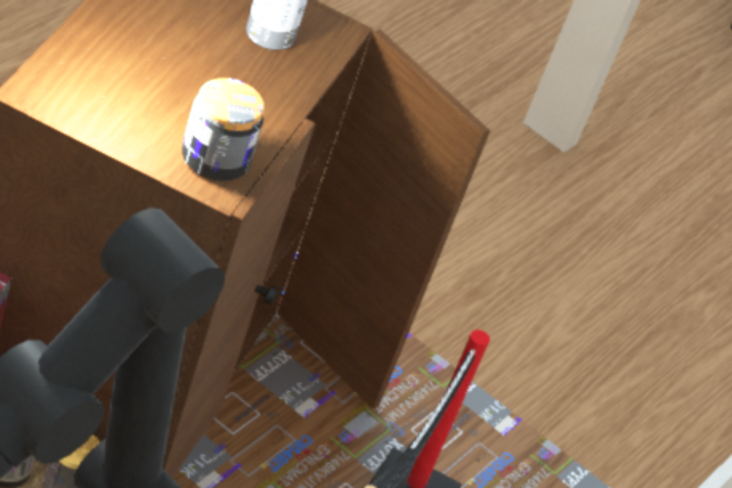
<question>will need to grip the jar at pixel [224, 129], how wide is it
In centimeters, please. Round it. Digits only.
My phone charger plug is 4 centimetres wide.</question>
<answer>8</answer>
